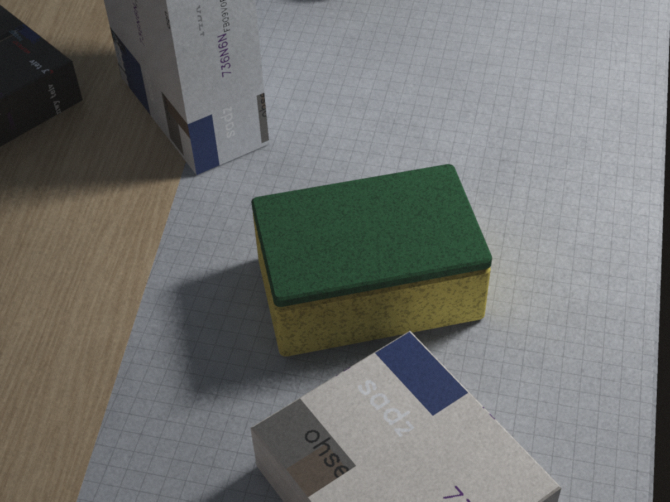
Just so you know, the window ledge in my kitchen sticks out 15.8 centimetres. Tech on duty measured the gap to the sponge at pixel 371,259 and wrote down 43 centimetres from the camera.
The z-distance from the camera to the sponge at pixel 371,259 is 43 centimetres.
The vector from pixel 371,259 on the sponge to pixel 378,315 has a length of 2.6 centimetres.
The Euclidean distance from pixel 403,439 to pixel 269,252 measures 9.7 centimetres.
